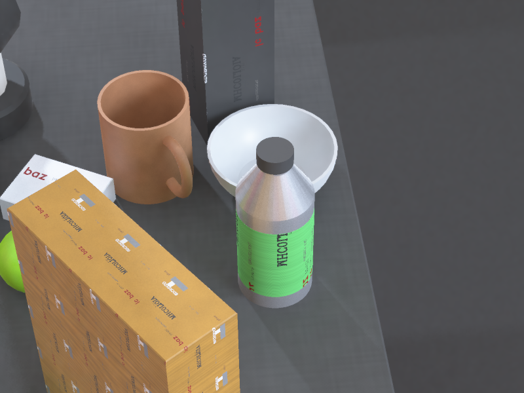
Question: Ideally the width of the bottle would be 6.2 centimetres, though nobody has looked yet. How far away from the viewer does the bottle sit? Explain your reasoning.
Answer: Physical size: about 6.3 cm
Endpoints: (236, 222), (313, 222)
Apparent size = 313 - 236 = 77 px
Focal length: about 1260 px
Depth = focal length * physical size / apparent size = 1260 * 6.3 / 77 = 103.1 cm
